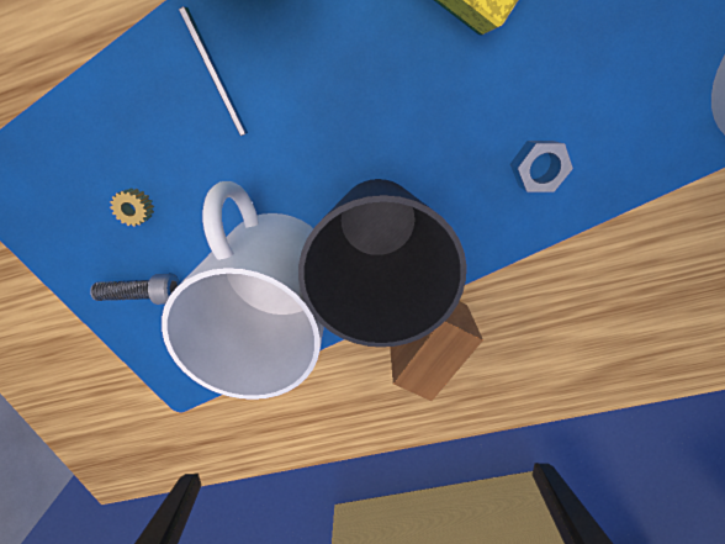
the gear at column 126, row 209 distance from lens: 0.287 meters
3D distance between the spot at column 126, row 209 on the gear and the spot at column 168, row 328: 0.123 meters
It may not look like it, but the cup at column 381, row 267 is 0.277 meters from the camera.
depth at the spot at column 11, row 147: 0.265 meters
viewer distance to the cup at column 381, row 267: 0.277 meters
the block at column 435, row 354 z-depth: 0.275 meters
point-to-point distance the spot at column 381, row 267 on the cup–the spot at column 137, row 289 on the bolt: 0.188 meters
